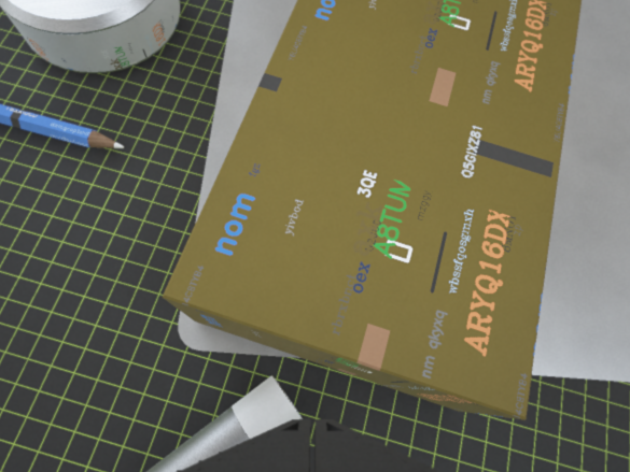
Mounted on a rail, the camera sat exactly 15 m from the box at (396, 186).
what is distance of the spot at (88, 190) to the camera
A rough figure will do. 21 centimetres
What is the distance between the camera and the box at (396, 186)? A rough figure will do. About 15 centimetres, going by the photo. Is 15 m a typo?
